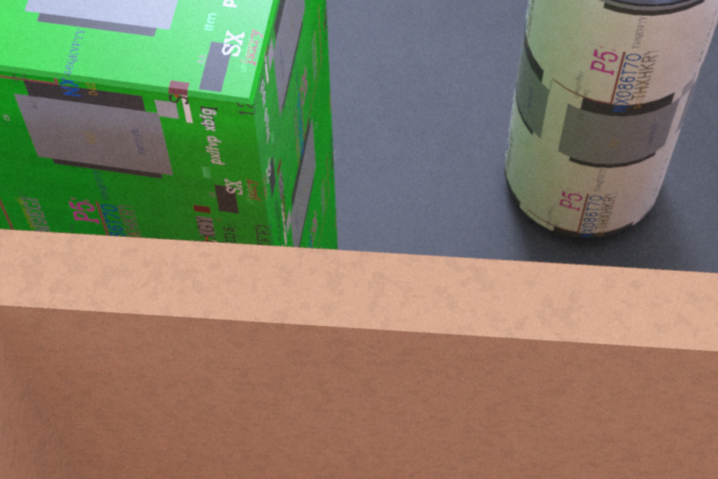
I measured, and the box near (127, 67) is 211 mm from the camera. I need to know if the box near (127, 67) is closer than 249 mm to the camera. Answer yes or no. Yes
